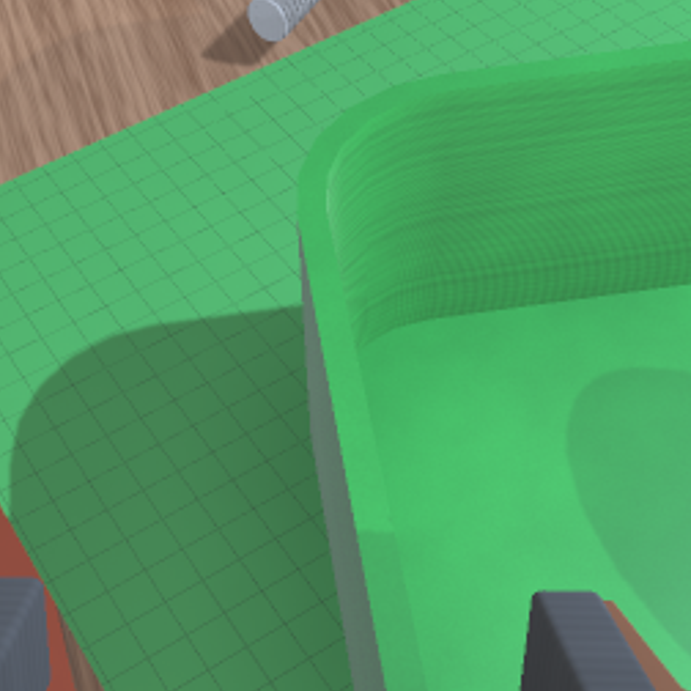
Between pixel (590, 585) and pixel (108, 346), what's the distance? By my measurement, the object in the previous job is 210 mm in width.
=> 142 mm.
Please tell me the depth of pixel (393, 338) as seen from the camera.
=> 275 mm.
